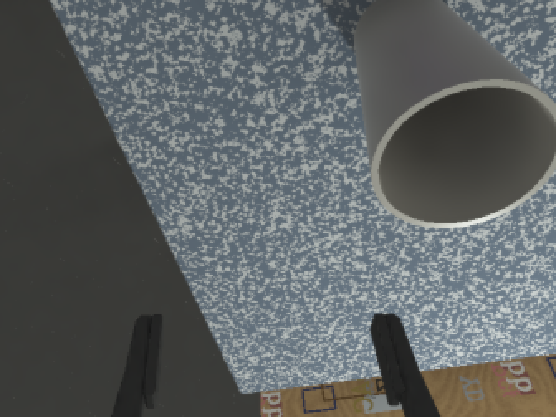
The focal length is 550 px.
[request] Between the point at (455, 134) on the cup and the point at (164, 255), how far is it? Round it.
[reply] 147 centimeters
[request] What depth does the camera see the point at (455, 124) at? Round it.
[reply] 29 centimeters
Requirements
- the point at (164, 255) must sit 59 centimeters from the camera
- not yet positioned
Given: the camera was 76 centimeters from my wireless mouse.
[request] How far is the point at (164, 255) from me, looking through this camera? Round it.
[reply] 168 centimeters
